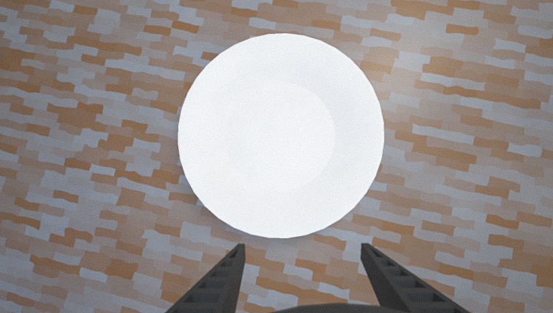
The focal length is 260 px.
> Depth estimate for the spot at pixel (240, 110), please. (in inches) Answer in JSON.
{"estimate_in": 10.9}
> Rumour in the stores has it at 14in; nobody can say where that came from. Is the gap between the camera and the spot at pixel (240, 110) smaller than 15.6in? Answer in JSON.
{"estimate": true}
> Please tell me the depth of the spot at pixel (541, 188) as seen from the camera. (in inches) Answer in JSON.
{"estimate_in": 9.8}
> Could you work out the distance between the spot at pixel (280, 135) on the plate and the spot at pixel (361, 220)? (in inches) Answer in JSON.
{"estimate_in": 4.8}
